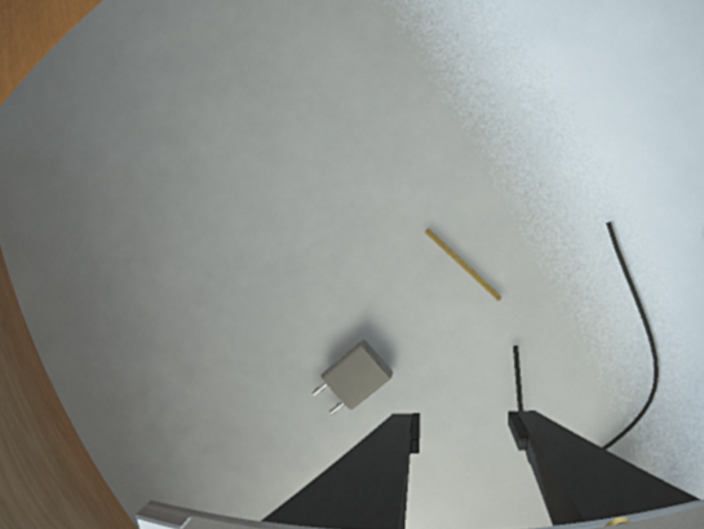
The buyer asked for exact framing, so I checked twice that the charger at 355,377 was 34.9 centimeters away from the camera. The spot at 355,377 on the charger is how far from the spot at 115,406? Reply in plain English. The Euclidean distance from the spot at 355,377 on the charger to the spot at 115,406 measures 27.6 centimeters.
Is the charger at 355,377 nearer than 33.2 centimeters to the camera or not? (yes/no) no
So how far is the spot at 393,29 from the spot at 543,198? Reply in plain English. The distance from the spot at 393,29 to the spot at 543,198 is 19.4 centimeters.
